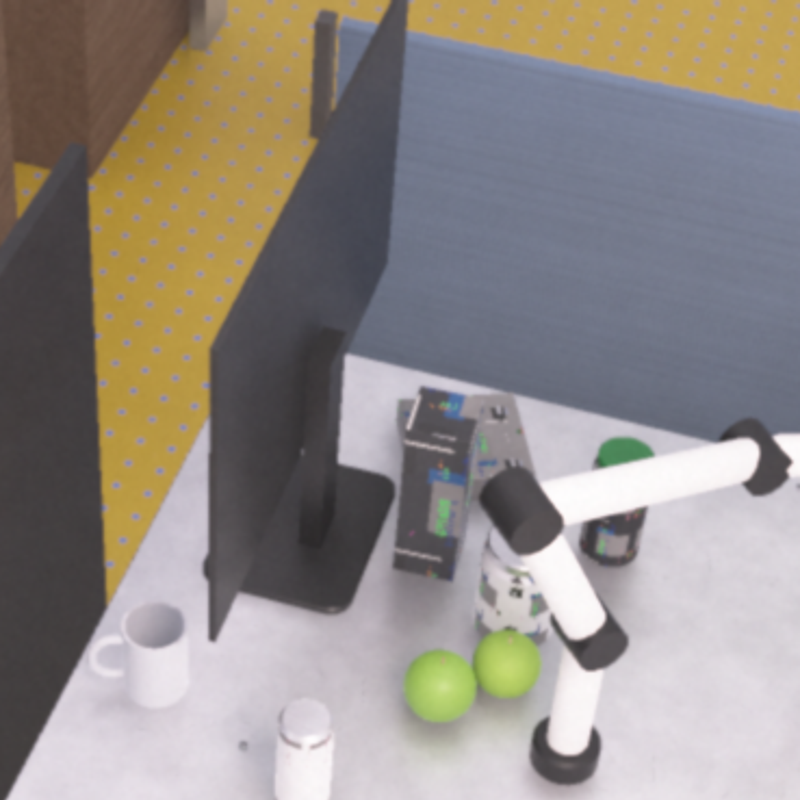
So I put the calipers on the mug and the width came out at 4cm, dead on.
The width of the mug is 4cm.
